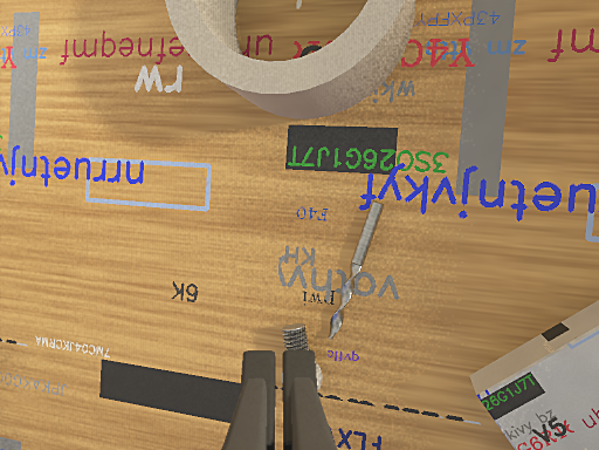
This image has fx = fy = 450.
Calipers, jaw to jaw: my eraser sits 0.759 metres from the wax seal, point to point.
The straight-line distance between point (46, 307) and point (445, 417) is 0.225 metres.
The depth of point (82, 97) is 0.252 metres.
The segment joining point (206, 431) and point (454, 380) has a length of 0.13 metres.
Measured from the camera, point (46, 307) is 0.261 metres away.
